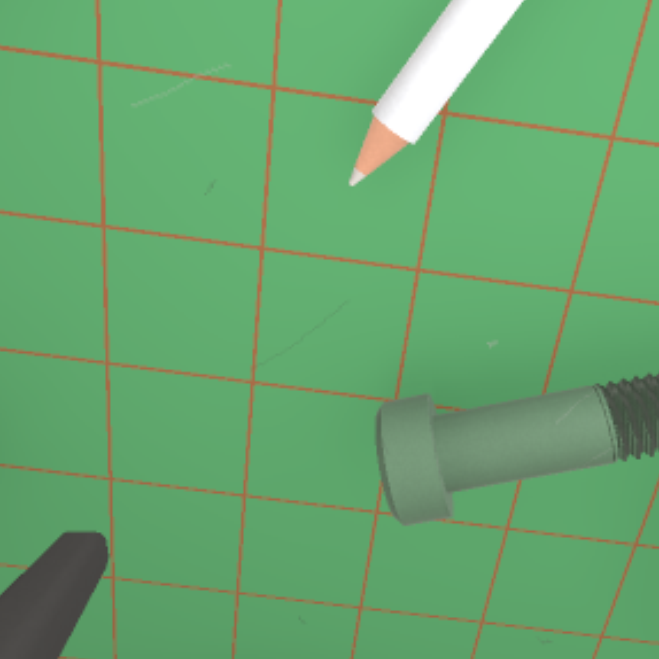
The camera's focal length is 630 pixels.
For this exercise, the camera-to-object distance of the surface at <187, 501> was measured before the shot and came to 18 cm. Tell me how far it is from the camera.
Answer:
18 cm
